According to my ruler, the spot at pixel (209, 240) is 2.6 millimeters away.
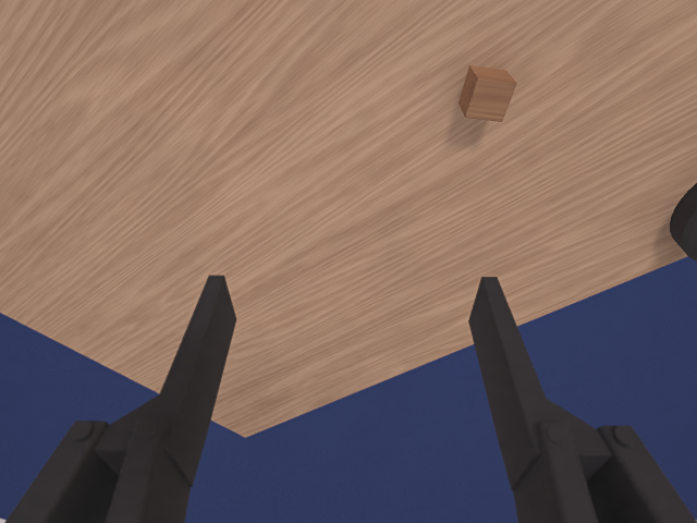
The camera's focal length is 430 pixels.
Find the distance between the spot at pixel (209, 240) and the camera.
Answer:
I think there's been a mix-up: it looks like 348 millimeters, not 2.6 millimeters.
